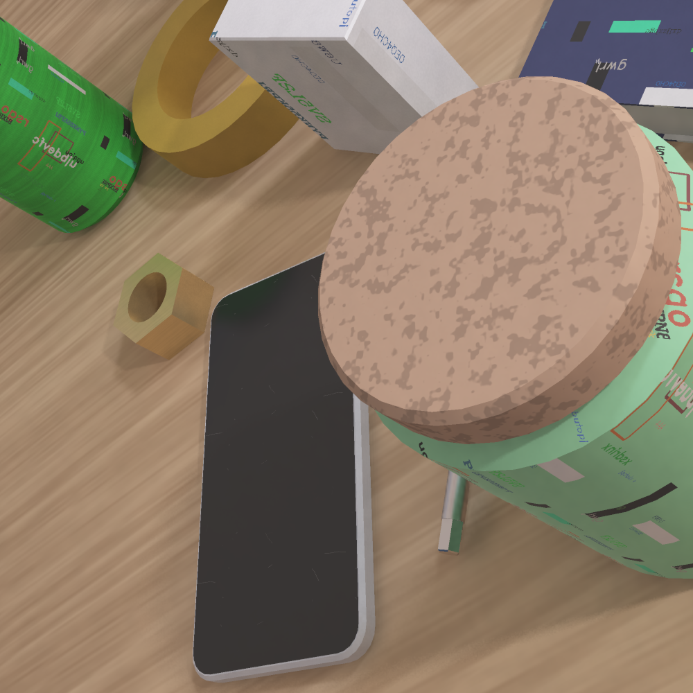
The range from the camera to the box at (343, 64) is 33.3 cm.
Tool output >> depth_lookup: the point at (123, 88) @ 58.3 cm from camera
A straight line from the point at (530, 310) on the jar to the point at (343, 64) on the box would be 19.7 cm long.
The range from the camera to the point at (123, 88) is 58.3 cm.
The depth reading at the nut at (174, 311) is 43.5 cm.
